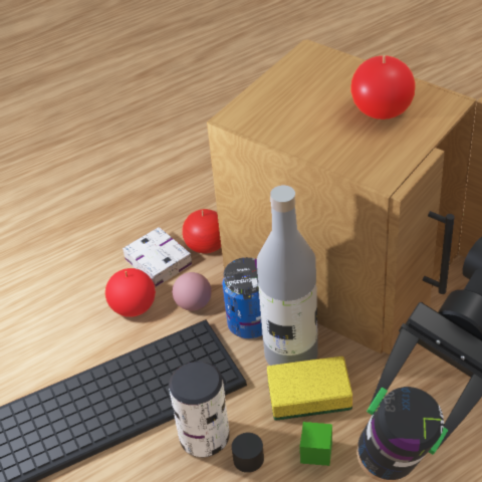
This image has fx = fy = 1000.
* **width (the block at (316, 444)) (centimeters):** 4
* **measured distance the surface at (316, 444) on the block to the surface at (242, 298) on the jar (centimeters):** 23
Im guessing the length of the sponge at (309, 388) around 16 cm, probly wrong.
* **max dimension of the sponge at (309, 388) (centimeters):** 11
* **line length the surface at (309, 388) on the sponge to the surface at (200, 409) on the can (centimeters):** 17
